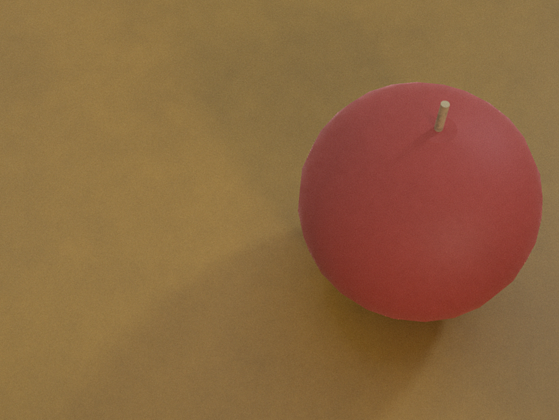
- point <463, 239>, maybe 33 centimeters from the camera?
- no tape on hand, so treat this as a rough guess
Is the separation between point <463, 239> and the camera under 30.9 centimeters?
Yes.
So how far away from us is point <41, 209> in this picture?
Approximately 30.7 centimeters.
